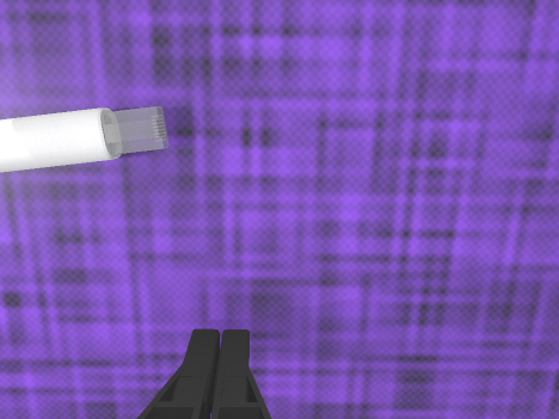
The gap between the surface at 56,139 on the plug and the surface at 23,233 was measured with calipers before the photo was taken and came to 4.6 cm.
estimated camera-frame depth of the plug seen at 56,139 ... 10.8 cm.
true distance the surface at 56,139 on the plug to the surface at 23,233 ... 4.6 cm.
